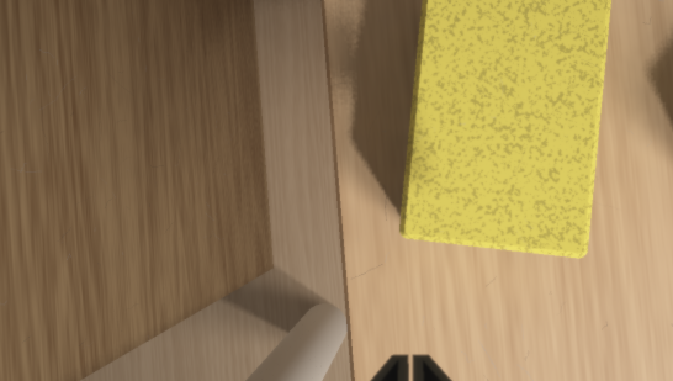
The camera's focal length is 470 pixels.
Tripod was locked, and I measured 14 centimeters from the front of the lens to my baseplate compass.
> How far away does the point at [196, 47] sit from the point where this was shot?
Roughly 72.1 centimeters from the viewpoint.
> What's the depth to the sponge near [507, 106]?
About 15.5 centimeters from the camera.
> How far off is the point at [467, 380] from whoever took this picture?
It's 19.6 centimeters away.
